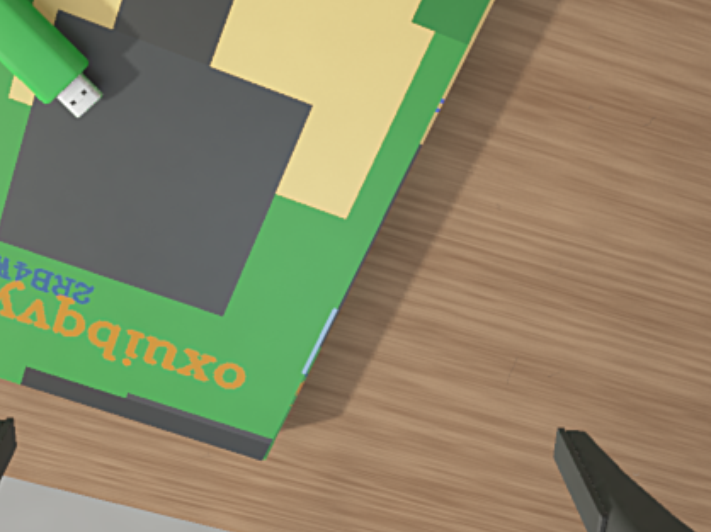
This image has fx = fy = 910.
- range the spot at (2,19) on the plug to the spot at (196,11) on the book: 0.042 m
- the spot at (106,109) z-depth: 0.204 m
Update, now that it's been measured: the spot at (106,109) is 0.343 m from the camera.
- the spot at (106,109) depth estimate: 0.343 m
